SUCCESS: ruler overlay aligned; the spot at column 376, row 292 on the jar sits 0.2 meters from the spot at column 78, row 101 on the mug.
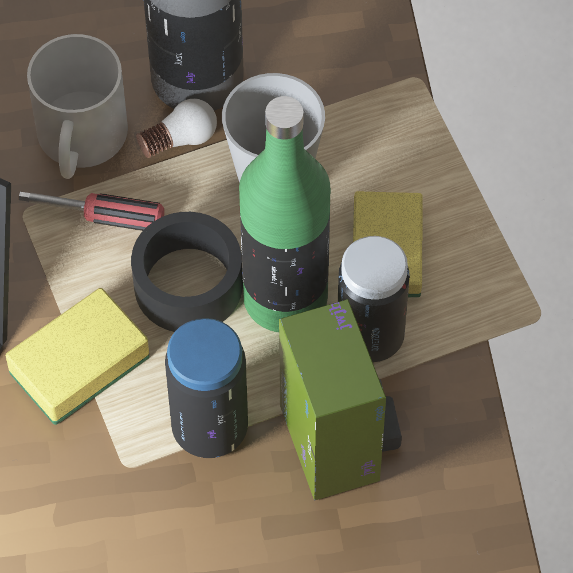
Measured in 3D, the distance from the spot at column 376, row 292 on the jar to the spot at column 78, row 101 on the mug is 0.2 meters.
